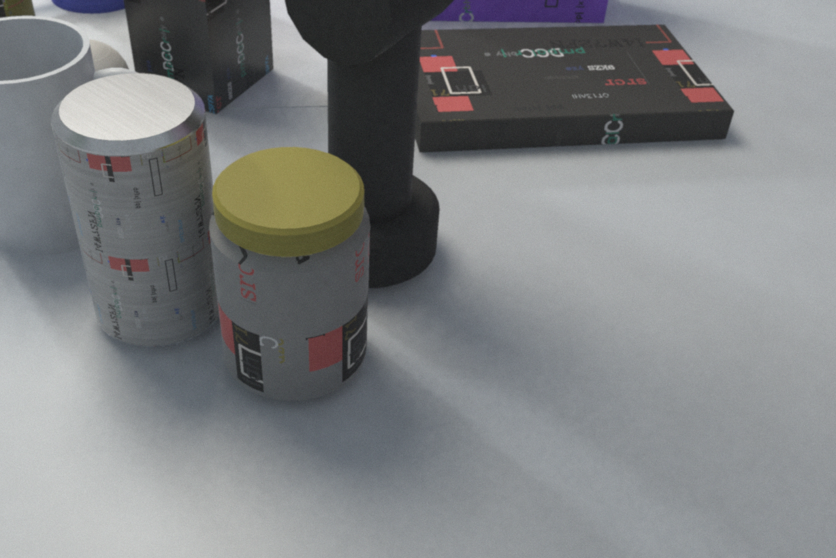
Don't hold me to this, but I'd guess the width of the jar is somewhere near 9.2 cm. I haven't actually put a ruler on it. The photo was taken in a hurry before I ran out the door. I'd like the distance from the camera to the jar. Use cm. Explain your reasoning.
Real size ≈ 6.8 cm
Endpoints: (214, 274), (368, 274)
Apparent size = 368 - 214 = 154 px
Focal length ≈ 930 px
Depth = focal length × real size / apparent size = 930 × 6.8 / 154 = 41.1 cm
